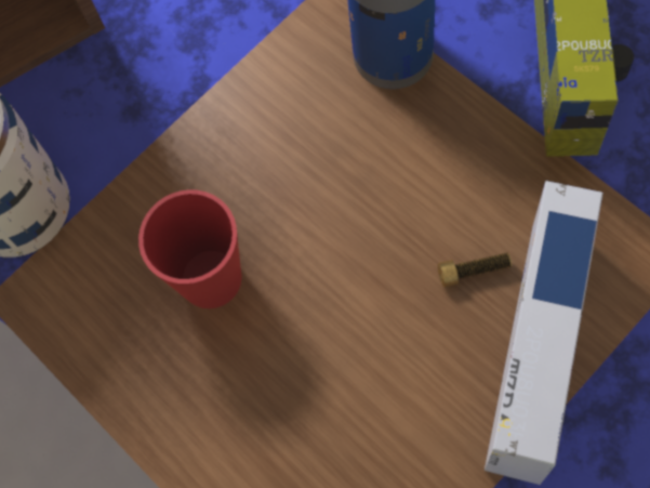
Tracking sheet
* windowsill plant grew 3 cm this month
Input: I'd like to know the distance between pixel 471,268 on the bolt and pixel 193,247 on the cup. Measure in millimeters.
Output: 207 mm.
